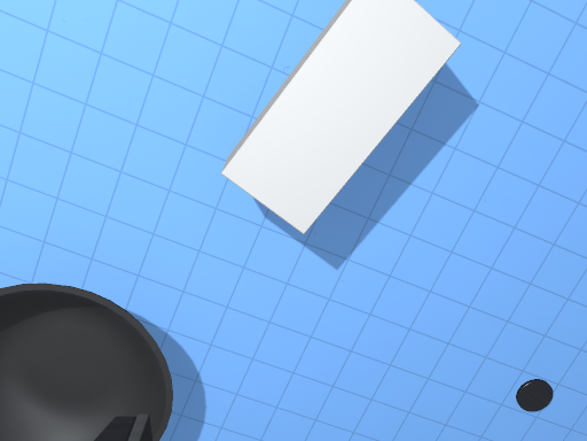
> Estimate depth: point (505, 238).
About 24.2 centimetres.
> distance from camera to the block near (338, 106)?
About 18.6 centimetres.
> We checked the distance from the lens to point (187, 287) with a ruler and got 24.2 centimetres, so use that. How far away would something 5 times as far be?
121 centimetres.
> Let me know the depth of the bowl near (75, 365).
About 24.7 centimetres.
